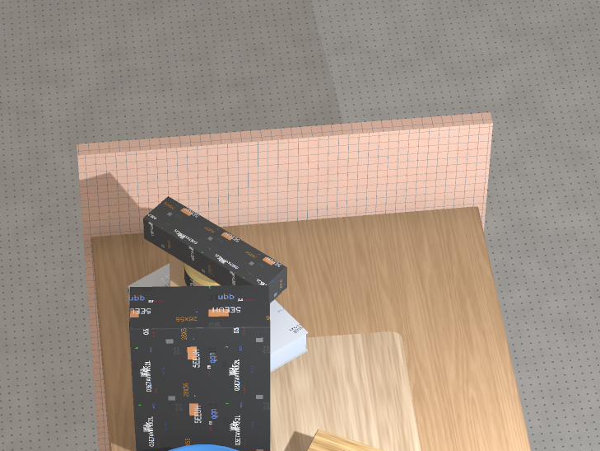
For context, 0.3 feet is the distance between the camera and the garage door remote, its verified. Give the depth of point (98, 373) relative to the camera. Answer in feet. 12.4 feet.
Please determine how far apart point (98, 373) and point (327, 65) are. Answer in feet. 4 feet.
